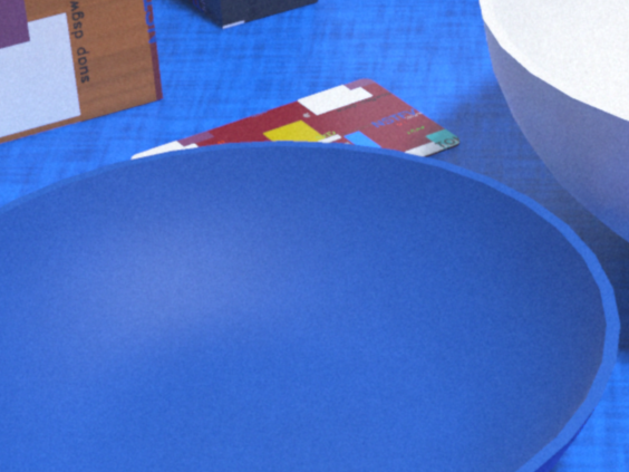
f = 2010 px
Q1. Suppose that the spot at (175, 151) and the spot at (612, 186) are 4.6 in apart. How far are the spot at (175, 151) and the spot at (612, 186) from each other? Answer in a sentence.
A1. The Euclidean distance from the spot at (175, 151) to the spot at (612, 186) measures 4.6 in.

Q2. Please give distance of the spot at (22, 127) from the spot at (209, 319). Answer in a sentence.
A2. The segment joining the spot at (22, 127) and the spot at (209, 319) has a length of 5.3 in.

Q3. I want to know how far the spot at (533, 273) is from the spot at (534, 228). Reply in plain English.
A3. Straight-line distance, the spot at (533, 273) to the spot at (534, 228): 0.4 in.

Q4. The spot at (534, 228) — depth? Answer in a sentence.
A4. Measured from the camera, the spot at (534, 228) is 19.2 in away.

